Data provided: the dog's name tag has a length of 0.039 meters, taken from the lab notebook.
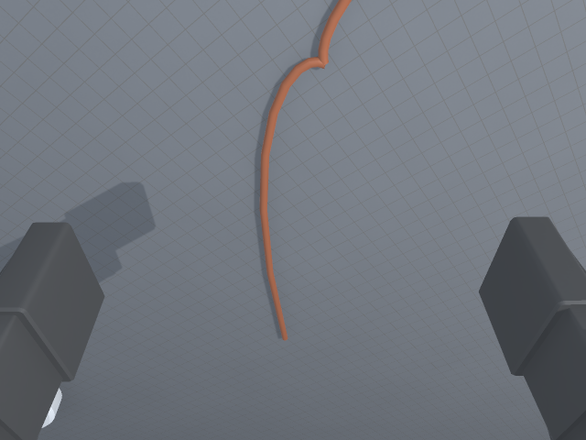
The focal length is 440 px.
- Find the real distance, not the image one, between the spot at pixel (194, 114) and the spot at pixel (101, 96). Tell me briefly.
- About 0.041 meters, straight-line.
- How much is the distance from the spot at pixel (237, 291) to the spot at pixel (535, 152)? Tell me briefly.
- Around 0.191 meters, point to point.
